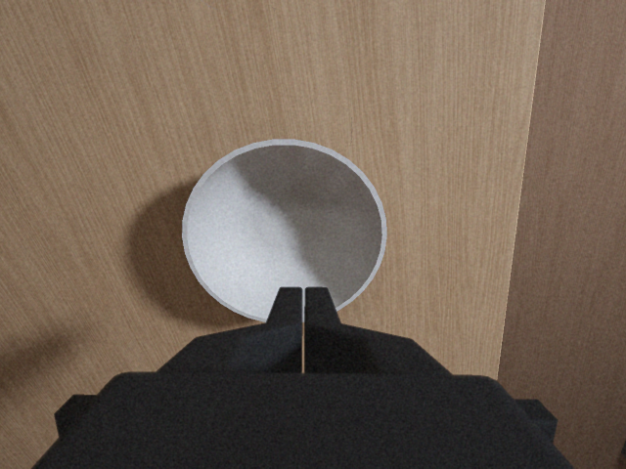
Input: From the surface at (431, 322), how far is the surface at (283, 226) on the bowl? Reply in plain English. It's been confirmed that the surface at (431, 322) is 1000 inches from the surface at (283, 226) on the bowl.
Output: About 6.5 inches, going by the photo. Is 1000 inches a typo?
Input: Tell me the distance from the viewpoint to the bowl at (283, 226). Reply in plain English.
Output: It's about 9.2 inches away.
